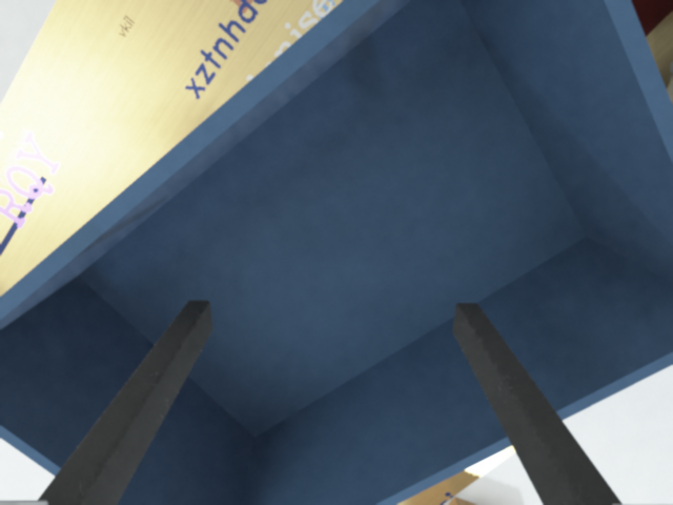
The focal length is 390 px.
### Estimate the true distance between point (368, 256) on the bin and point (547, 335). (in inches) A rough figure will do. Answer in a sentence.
They're about 3 in apart.

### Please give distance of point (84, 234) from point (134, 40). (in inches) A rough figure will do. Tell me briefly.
~4 in

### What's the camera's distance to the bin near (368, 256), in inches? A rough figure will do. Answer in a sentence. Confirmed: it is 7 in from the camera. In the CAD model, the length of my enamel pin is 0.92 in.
The answer is 7 in.

